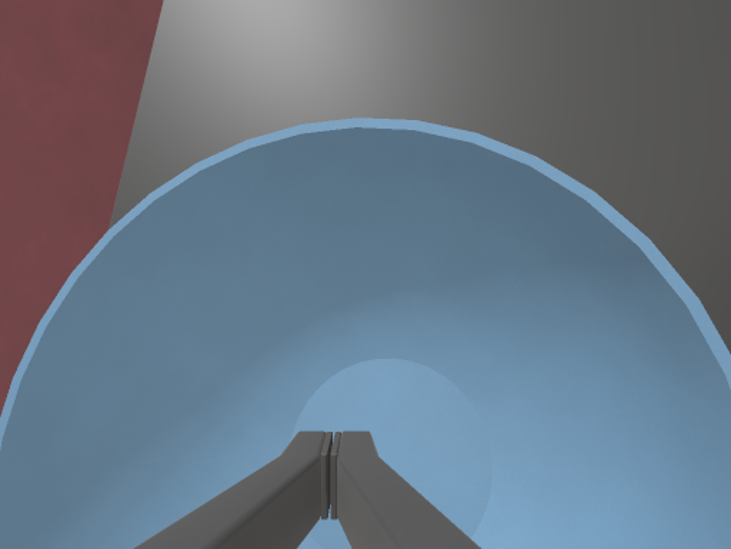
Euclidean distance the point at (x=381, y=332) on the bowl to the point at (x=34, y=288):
23.7 inches
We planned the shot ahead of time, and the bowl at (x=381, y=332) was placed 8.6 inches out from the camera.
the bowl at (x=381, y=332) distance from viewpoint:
8.6 inches
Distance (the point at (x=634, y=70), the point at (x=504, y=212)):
4.5 inches
